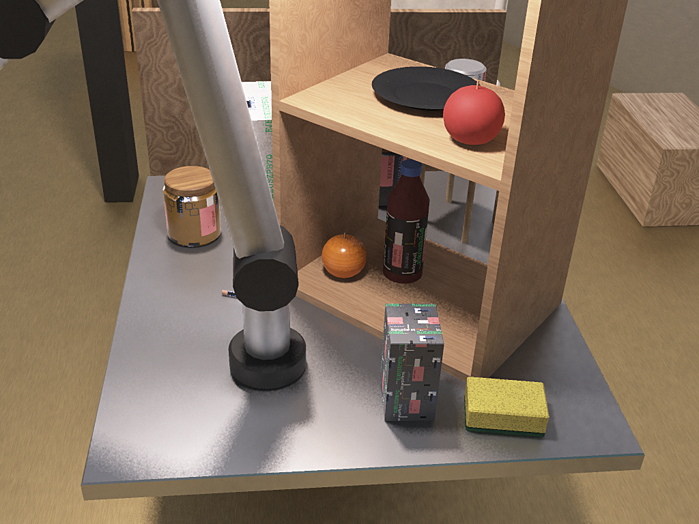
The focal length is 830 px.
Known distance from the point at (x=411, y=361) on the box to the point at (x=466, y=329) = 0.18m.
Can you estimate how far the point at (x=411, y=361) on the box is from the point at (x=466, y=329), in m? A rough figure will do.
0.18m
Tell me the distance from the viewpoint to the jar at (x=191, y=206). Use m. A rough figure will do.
1.09m
